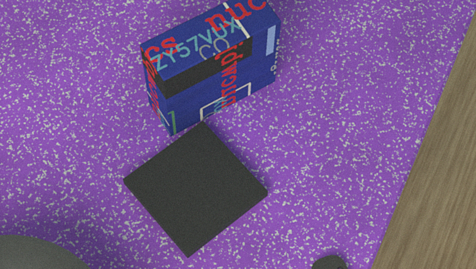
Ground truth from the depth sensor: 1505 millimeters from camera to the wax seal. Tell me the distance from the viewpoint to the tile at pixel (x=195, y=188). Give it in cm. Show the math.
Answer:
Actual size ≈ 6.6 cm
Opposite edges: (154, 219), (235, 155)
Size in the image = √((235 − 154)² + (219 − 155)²) = 103 px
Focal length ≈ 920 px
Distance = focal length × actual size ÷ size in the image = 920 × 6.6 ÷ 103 = 59.0 cm
